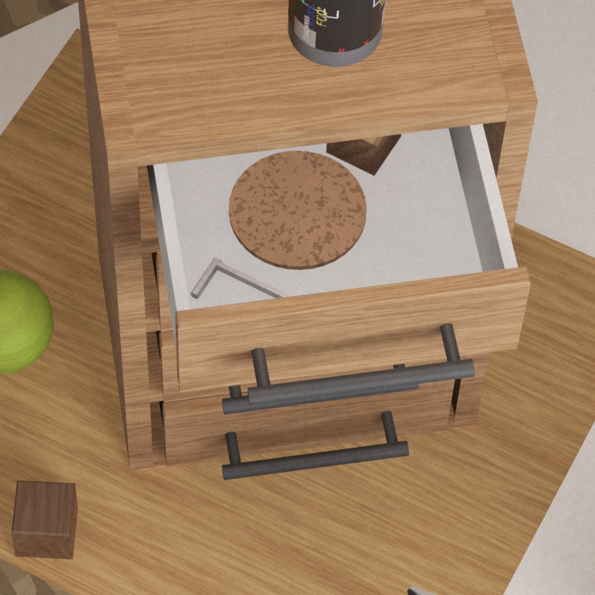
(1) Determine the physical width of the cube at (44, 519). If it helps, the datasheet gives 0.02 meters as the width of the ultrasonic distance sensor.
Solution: It's about 0.05 meters across.
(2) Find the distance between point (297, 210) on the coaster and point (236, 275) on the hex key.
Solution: Around 0.06 meters.
